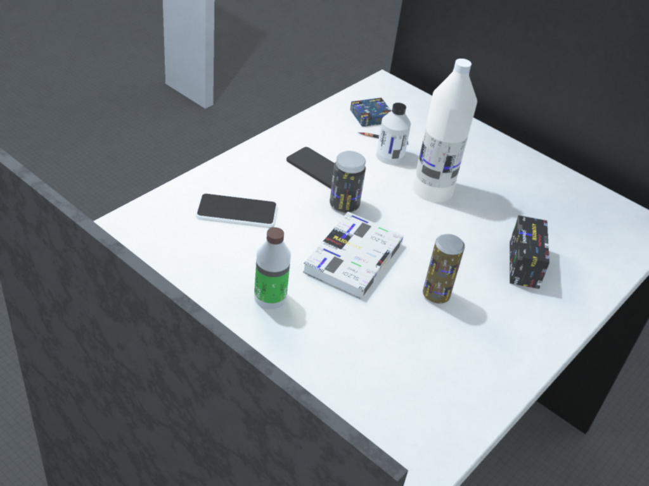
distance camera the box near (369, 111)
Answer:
76.3 inches.
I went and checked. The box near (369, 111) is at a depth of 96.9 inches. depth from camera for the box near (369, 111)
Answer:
96.9 inches.
